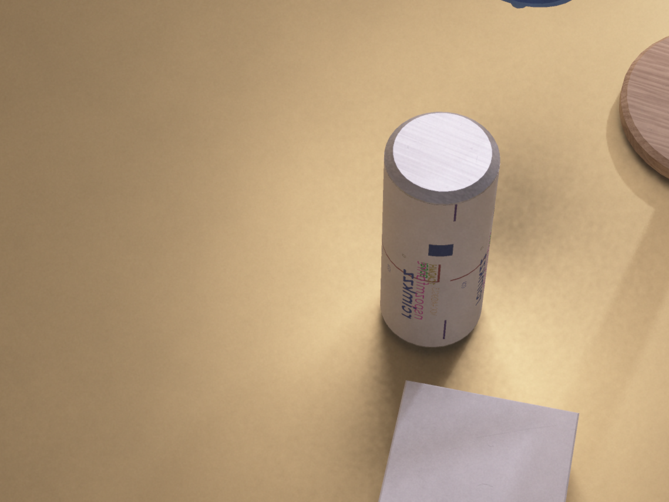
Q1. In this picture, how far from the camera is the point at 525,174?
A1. 88.7 cm

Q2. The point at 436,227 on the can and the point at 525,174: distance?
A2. 17 cm

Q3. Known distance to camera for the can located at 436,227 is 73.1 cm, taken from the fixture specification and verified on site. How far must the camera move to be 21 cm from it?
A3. 52.1 cm

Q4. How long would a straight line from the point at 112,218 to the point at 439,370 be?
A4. 20 cm

